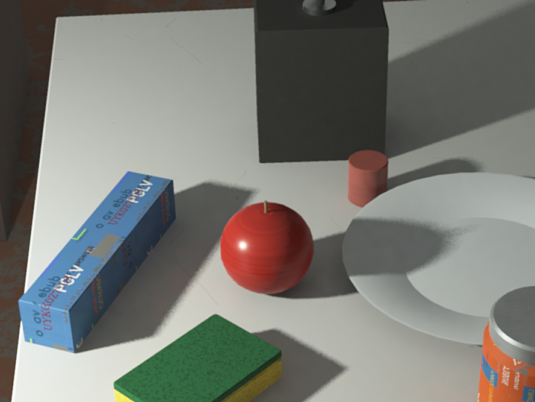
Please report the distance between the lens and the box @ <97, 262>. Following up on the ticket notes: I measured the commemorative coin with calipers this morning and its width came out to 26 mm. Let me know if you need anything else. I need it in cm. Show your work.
Actual size: about 5.7 cm
Opposite edges: (70, 239), (127, 282)
Size in the image = sqrt((127 - 70)^2 + (282 - 239)^2) = 71 px
Focal length: about 1400 px
Depth = focal length * actual size / size in the image = 1400 * 5.7 / 71 = 112.4 cm
